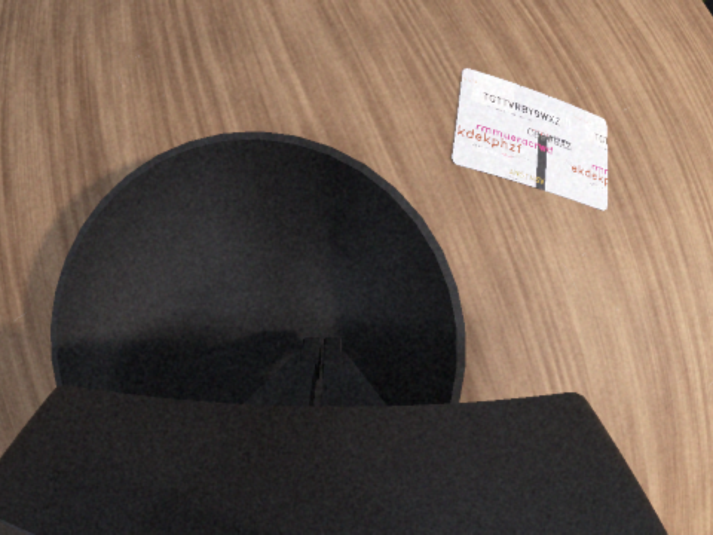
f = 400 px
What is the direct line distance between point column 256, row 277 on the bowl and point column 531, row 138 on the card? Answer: 14.1 cm
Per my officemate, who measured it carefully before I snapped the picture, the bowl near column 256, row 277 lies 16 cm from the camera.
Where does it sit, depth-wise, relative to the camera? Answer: 16 cm
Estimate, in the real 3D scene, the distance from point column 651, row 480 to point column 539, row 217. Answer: 16.9 cm
